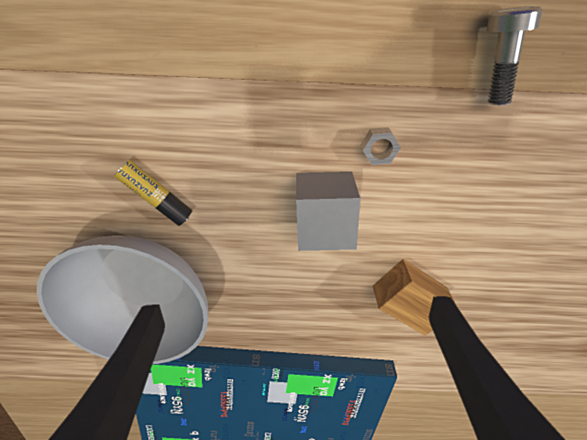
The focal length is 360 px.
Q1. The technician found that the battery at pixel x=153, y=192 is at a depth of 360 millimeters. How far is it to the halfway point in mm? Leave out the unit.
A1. 180

